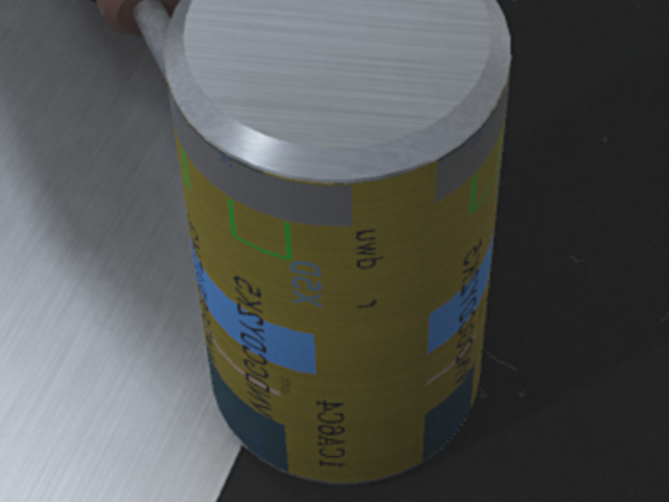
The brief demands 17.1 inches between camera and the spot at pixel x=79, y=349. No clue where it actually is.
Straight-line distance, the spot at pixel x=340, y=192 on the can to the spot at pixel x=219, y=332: 2.9 inches.
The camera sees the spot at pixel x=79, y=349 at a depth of 16.5 inches.
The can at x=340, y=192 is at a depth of 11.8 inches.
